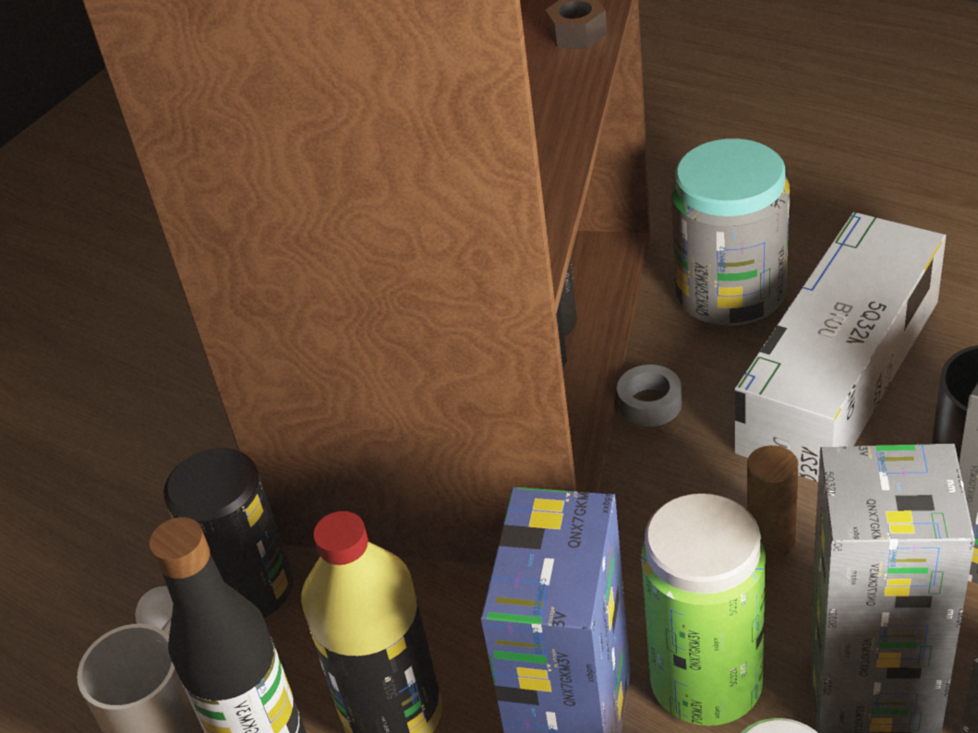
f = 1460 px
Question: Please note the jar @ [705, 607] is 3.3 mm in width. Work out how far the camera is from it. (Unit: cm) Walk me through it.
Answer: 3.3 mm can't be right, so I'll go by the picture.
Actual size ≈ 6.8 cm
Edge pixels: (645, 609), (763, 609)
Apparent size = 763 - 645 = 118 px
Depth = focal length · actual size / apparent size = 1460 · 6.8 / 118 = 84.1 cm
